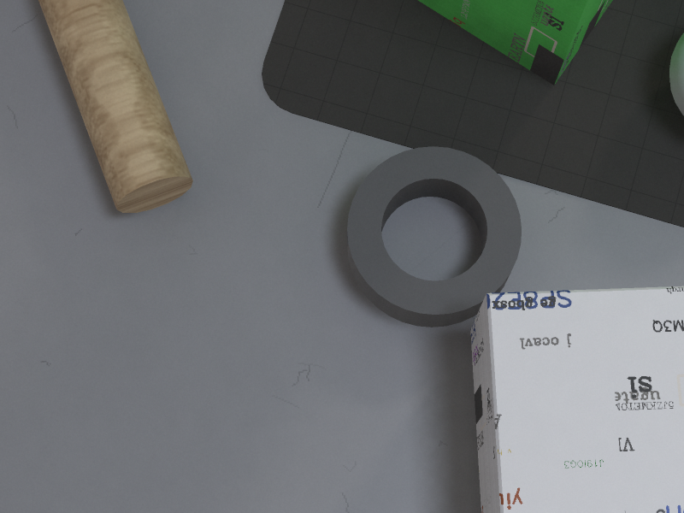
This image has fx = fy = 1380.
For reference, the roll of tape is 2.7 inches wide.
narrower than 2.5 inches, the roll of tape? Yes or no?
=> no
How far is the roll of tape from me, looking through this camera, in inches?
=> 21.9
